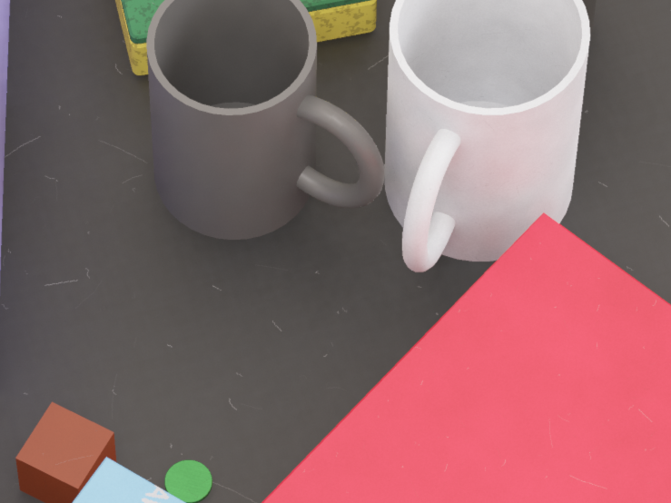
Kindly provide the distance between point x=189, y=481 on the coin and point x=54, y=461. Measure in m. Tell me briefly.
approx 0.06m
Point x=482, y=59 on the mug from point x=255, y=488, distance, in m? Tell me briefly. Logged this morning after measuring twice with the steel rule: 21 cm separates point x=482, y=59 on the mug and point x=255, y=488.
It's 0.21m, as stated.
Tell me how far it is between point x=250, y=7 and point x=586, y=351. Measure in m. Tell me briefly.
It comes to 0.2m.
